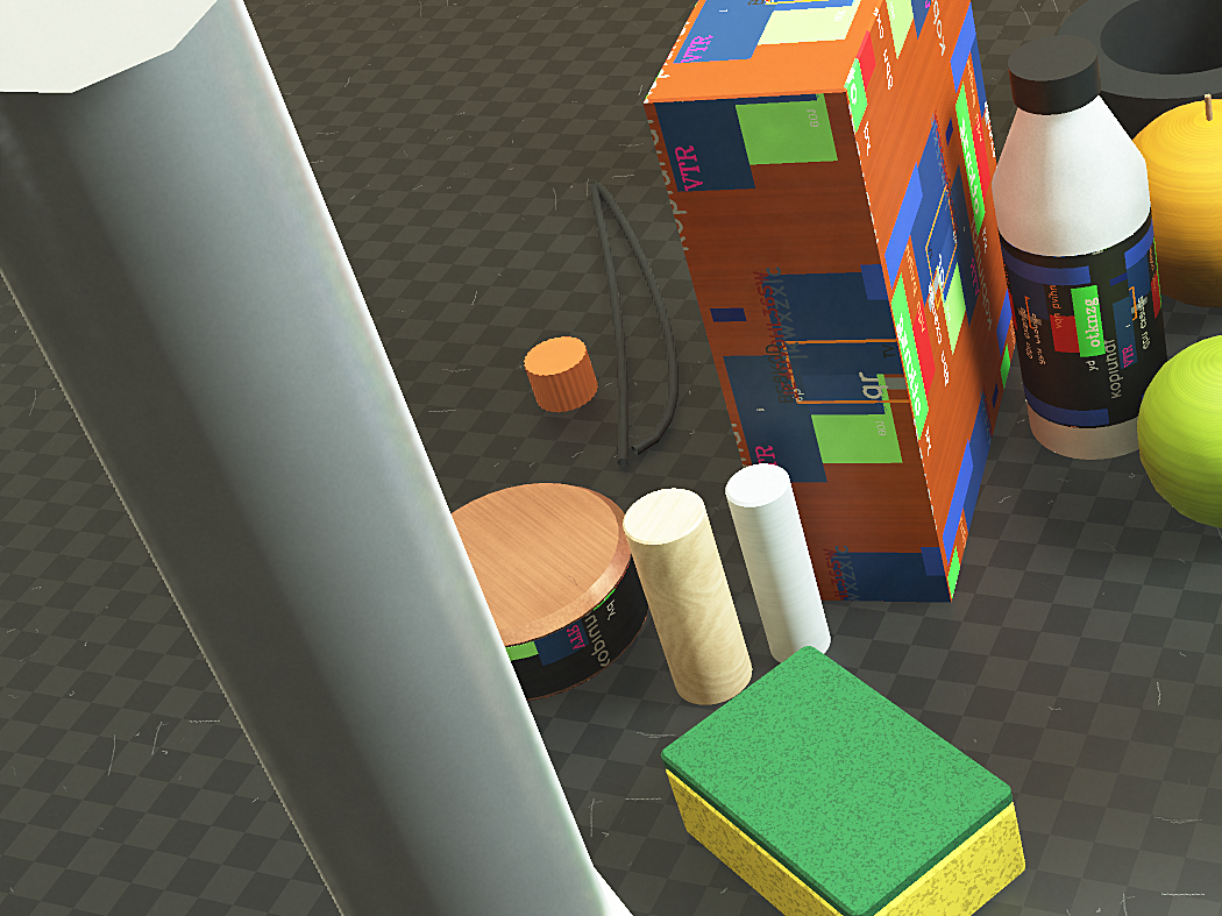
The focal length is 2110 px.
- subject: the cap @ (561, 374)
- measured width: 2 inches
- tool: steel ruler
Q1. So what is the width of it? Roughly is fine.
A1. 2 inches.

